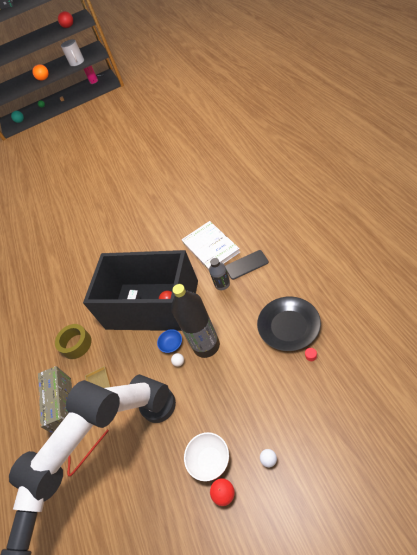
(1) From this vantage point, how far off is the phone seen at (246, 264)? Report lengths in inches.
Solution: 57.4 in.
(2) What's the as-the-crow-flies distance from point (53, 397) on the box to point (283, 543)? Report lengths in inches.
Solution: 28.4 in.
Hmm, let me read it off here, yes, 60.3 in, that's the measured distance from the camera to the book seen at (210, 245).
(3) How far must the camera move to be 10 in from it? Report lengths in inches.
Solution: 50.3 in.
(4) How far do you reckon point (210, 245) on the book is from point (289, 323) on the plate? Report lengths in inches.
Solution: 16.9 in.
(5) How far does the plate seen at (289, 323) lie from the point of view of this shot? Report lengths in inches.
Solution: 50.7 in.
